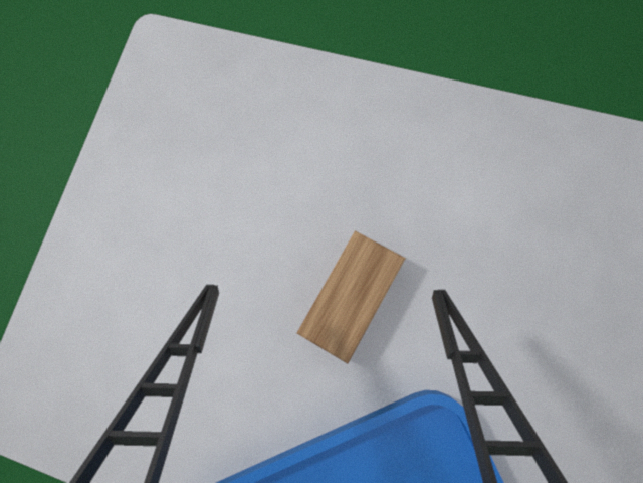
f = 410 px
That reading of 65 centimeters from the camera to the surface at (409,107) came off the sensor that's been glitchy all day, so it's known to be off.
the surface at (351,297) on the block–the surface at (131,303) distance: 13 centimeters.
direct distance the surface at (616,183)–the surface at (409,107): 12 centimeters.
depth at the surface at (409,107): 25 centimeters.
